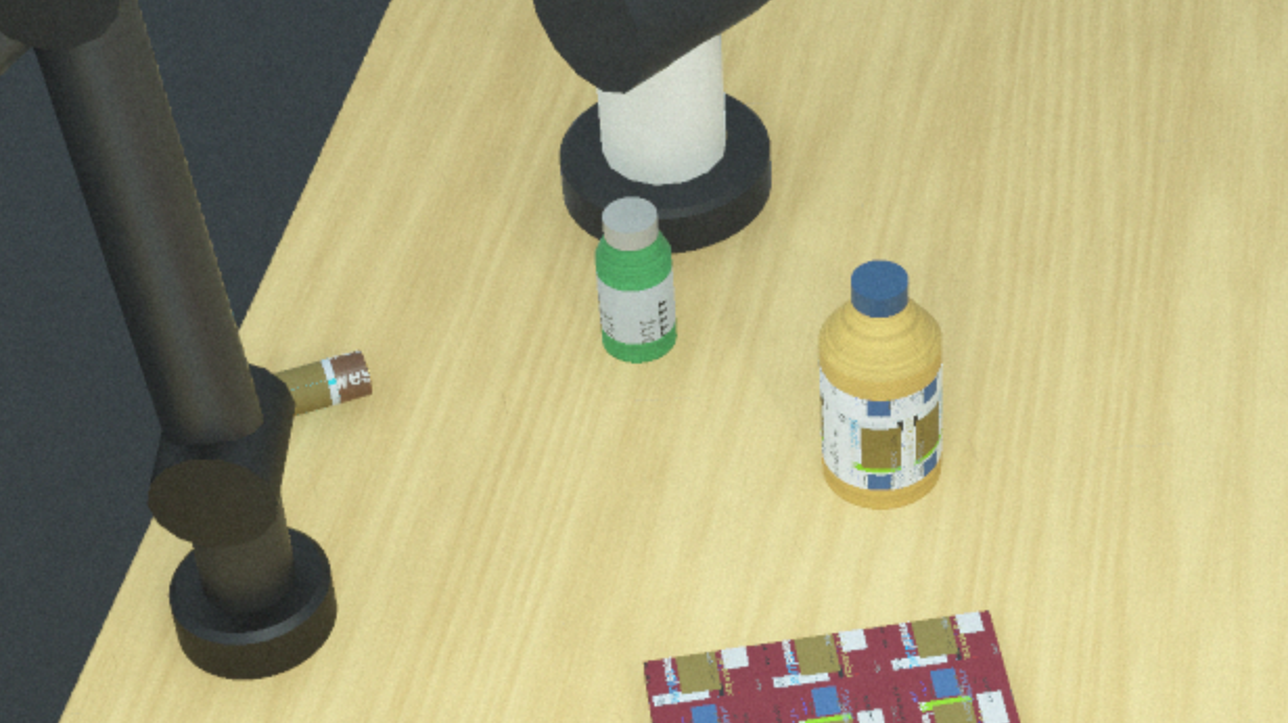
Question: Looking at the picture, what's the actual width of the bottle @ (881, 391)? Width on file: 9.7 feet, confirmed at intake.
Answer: It looks closer to 0.2 feet, so I'd double-check that 9.7 feet.

